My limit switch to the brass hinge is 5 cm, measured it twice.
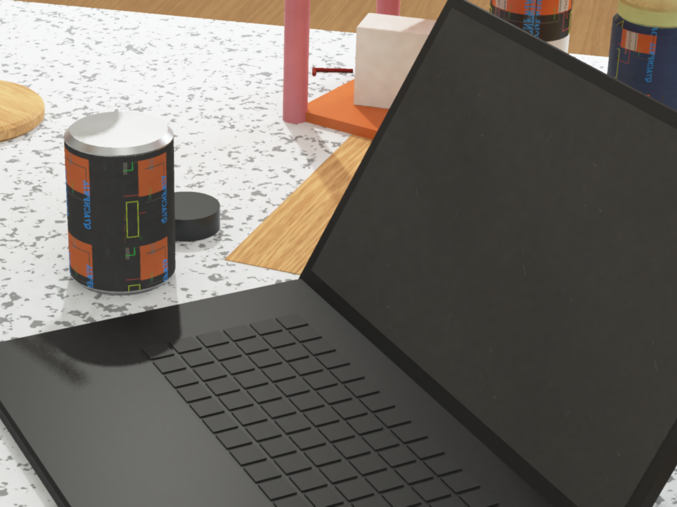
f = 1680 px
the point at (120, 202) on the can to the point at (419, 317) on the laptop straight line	22 cm
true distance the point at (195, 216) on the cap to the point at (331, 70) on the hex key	38 cm
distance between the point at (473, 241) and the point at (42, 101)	55 cm
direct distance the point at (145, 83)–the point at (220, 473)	66 cm
